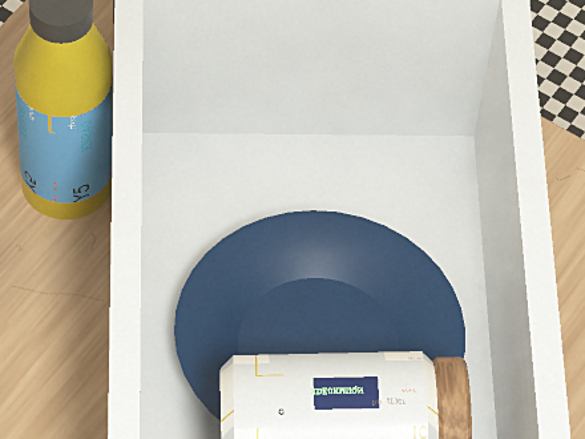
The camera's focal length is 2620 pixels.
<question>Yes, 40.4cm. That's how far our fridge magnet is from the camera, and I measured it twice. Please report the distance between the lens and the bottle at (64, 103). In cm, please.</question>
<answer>125.2cm</answer>
